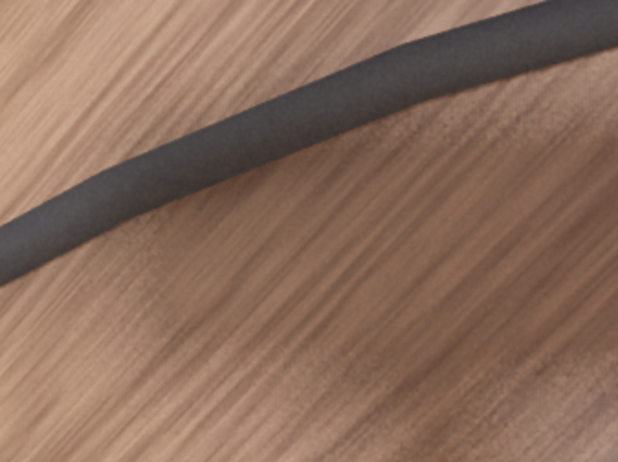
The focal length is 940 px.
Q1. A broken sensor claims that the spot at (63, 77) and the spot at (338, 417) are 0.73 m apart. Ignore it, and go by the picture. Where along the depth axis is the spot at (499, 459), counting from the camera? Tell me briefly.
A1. 0.094 m from the camera.

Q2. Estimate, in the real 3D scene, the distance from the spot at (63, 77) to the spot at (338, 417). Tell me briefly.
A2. Approximately 0.05 m.

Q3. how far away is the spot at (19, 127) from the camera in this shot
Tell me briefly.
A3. Roughly 0.108 m from the viewpoint.

